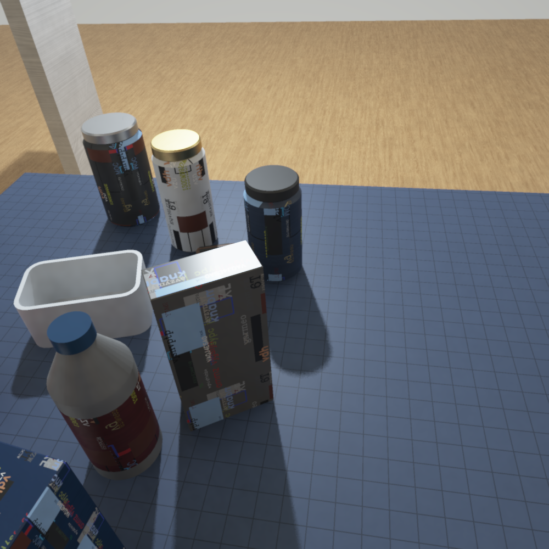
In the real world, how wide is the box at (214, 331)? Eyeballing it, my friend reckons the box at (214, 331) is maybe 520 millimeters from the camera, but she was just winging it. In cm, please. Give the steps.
Distance from the camera ≈ 37.6 cm
Endpoints: (166, 350), (266, 319)
Apparent span = √((266 - 166)² + (350 - 319)²) = 105 px
Focal length ≈ 470 px
True span = distance from the camera · apparent span / focal length = 37.6 · 105 / 470 = 8.4 cm
